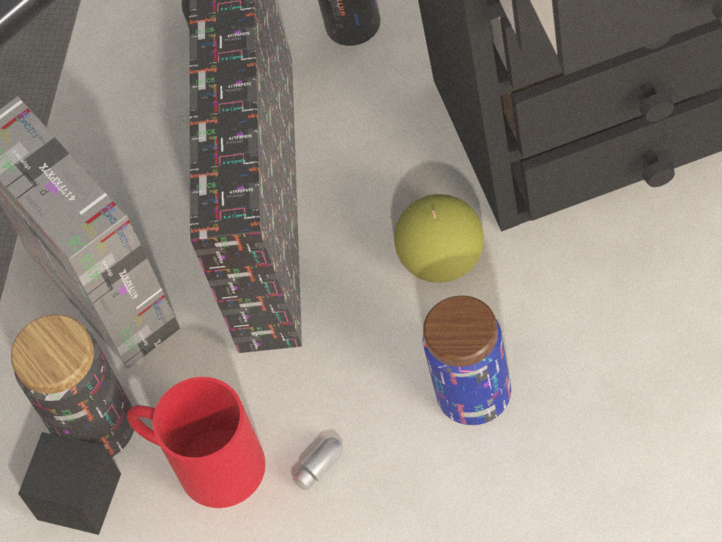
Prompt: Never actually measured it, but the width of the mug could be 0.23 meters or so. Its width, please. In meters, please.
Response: 0.07

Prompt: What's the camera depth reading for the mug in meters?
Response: 1.74

